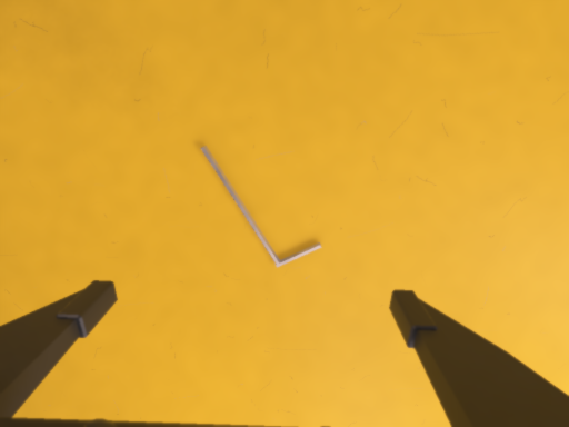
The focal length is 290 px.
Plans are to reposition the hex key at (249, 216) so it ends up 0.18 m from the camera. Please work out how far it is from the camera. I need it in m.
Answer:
0.165 m
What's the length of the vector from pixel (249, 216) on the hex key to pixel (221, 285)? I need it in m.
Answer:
0.054 m
